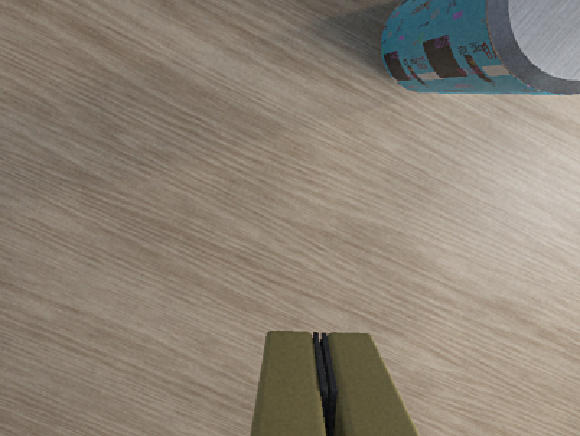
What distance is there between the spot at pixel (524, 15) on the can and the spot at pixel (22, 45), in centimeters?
24.8 cm
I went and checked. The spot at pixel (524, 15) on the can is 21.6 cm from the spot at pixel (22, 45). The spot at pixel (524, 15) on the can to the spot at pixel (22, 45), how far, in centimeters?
21.6 cm
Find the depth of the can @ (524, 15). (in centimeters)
10.9 cm
